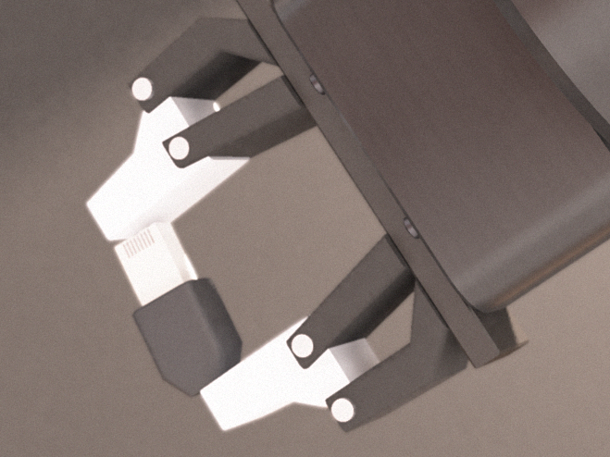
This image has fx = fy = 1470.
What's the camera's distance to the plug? 31.2 centimetres
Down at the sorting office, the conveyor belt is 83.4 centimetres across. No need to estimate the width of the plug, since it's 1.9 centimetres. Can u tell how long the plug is 3.7 centimetres
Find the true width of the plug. 1.9 centimetres
